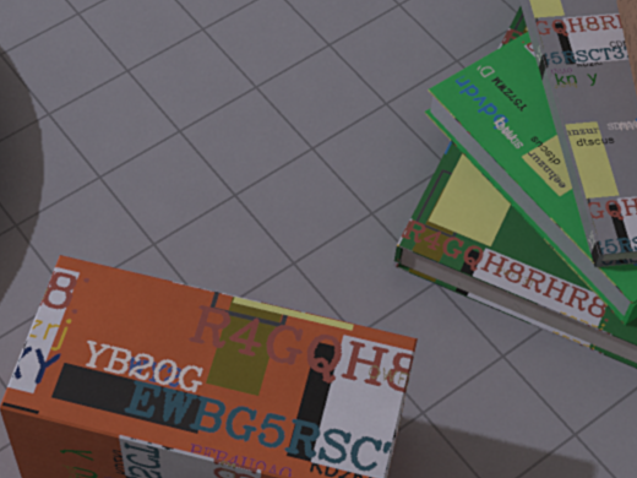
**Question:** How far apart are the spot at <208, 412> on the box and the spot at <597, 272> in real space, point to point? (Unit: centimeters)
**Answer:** About 17.7 cm

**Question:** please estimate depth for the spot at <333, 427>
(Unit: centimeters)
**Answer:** About 48.8 cm

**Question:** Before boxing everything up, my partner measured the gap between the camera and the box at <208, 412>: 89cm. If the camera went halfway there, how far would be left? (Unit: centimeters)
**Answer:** 44.5 cm

